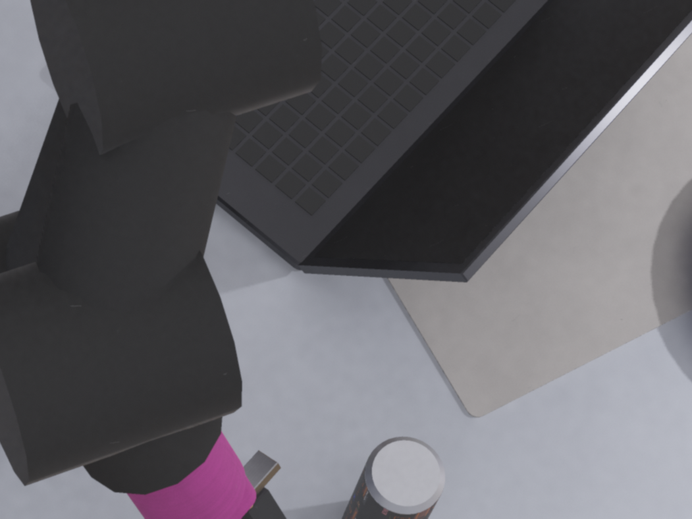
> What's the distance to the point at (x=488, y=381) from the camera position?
1.92 metres
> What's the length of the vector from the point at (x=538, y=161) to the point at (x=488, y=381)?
0.19 metres
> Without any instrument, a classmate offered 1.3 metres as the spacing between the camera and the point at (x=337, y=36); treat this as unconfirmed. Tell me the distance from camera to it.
1.99 metres
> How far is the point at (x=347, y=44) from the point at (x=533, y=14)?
0.15 metres
